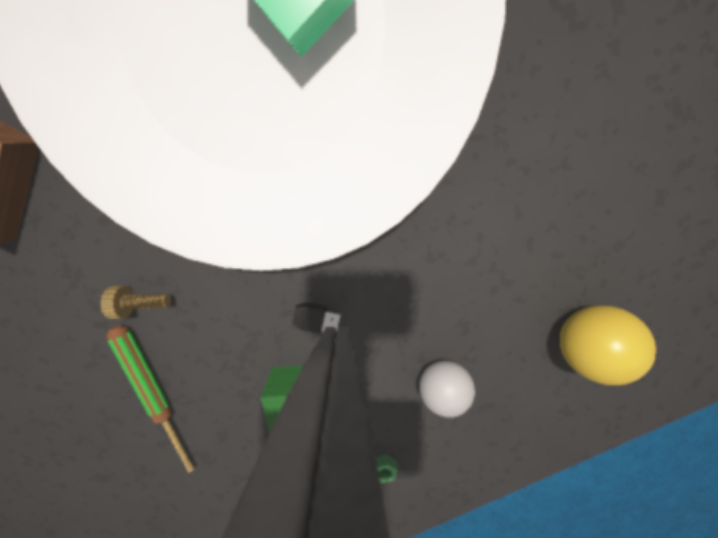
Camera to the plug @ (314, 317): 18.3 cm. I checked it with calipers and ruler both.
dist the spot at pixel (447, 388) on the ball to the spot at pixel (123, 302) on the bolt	16.8 cm
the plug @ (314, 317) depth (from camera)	18.3 cm
